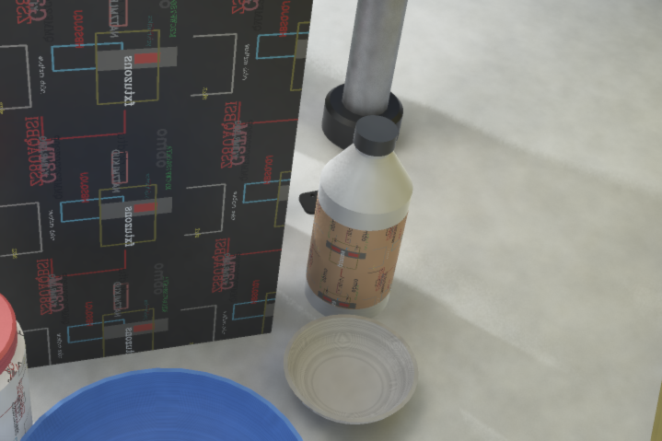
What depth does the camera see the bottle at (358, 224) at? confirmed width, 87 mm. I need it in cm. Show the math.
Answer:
Real size ≈ 8.7 cm (as stated)
Endpoints: (315, 210), (404, 224)
Size in the image = √((404 − 315)² + (224 − 210)²) = 90 px
Focal length ≈ 1070 px
Depth = focal length × real size ÷ size in the image = 1070 × 8.7 ÷ 90 = 103.4 cm
